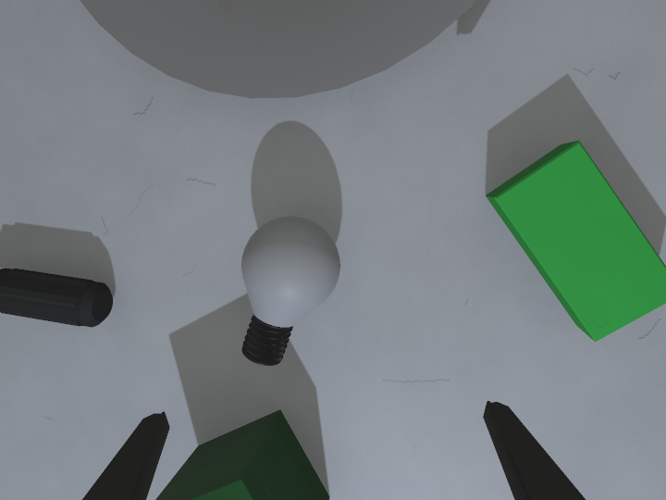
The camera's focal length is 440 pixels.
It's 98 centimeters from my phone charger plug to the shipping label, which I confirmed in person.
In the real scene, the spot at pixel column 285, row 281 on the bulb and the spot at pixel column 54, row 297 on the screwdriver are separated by 10.7 centimeters, point to point.
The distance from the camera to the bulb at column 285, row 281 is 14.6 centimeters.
